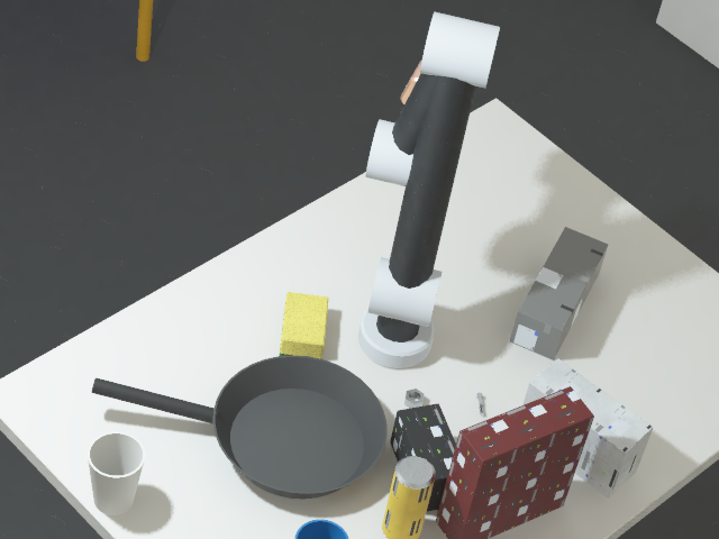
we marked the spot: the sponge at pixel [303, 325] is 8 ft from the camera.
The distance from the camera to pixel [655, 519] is 10 ft.
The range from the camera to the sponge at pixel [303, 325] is 8 ft.
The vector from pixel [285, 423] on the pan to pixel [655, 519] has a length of 3 ft.
